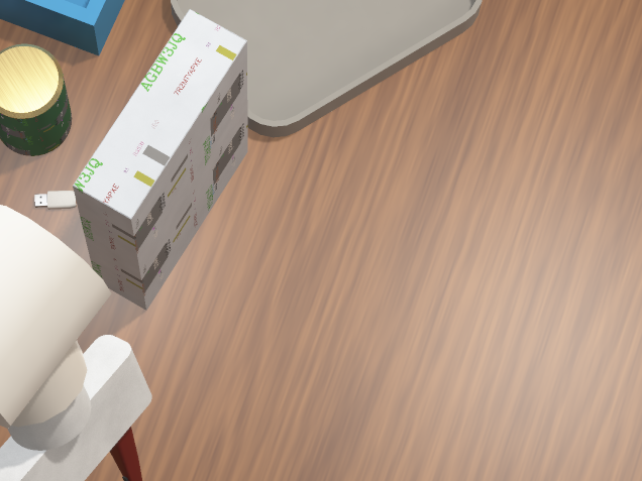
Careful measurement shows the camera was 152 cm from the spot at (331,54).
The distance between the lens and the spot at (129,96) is 151 cm.
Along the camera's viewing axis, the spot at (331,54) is 152 cm out.
